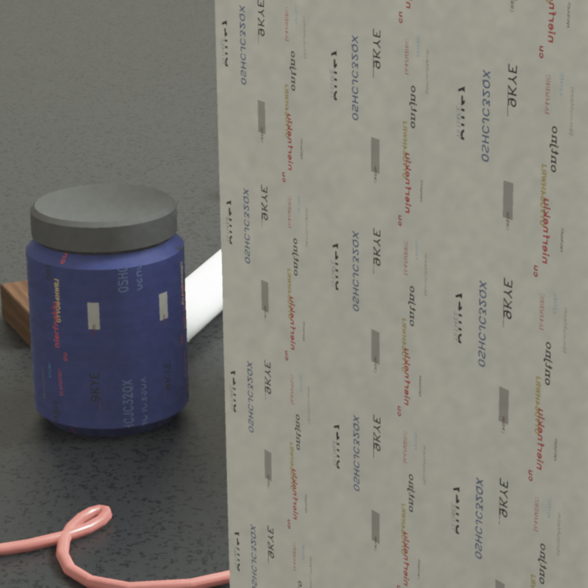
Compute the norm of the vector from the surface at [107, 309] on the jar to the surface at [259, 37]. Close to 26.2 centimetres.
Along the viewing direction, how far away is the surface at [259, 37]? I'd estimate 65 centimetres.
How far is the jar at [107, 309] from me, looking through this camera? It's roughly 88.7 centimetres from the lens.
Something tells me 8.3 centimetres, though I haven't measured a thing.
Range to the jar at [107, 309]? The camera is 88.7 centimetres from the jar at [107, 309].
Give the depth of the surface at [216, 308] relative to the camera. Looks like 103.7 centimetres.
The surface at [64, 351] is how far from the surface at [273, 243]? Roughly 25.2 centimetres.
